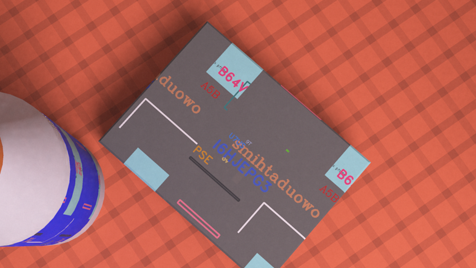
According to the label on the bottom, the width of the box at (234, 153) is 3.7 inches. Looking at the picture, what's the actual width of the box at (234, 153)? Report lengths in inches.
3.7 inches
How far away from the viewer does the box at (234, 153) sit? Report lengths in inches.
13.6 inches
